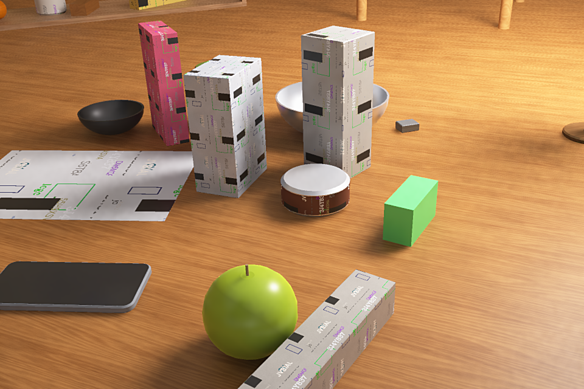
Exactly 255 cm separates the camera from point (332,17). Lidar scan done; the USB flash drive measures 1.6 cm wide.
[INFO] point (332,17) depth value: 255 cm
